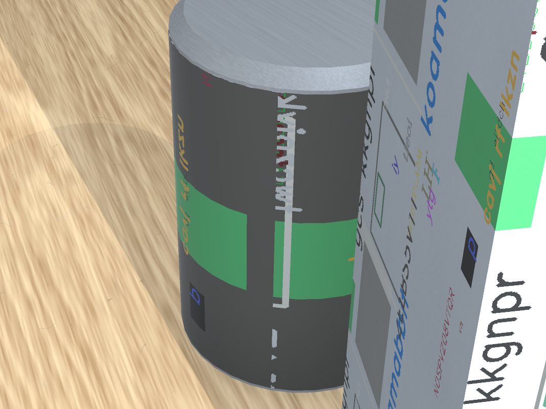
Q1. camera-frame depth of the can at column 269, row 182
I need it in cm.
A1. 25.9 cm.

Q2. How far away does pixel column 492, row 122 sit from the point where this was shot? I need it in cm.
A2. 14.2 cm.

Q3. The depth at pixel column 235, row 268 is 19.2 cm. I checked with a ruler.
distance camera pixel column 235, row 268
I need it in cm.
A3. 19.2 cm.

